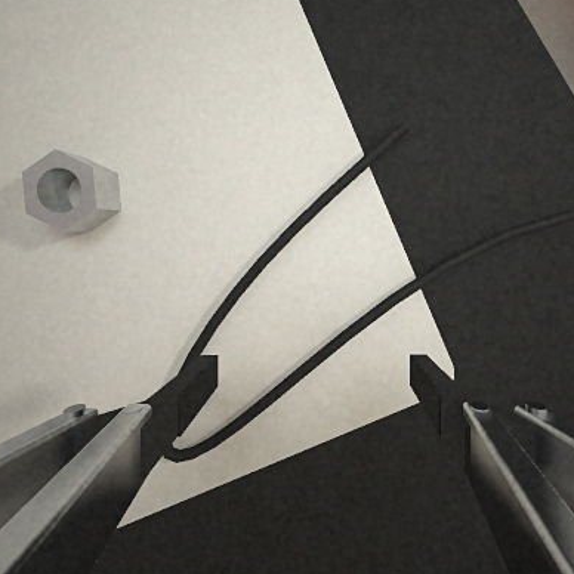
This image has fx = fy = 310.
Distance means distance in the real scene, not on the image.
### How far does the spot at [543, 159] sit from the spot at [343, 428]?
203 millimetres.

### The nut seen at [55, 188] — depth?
193 millimetres.

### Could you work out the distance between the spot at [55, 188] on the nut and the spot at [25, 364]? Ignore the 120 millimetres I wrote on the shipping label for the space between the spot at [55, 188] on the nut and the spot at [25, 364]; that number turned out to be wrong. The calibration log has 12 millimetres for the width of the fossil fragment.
111 millimetres.

